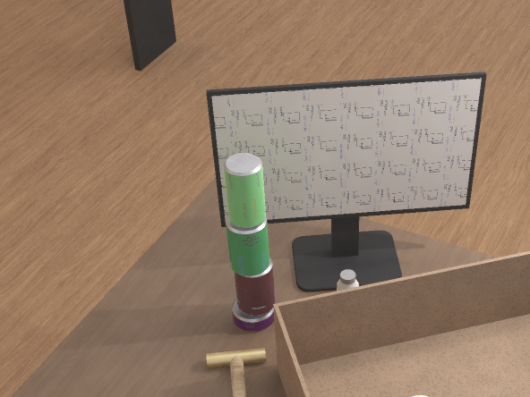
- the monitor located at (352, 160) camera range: 1.72 meters
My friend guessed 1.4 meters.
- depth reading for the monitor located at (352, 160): 1.72 meters
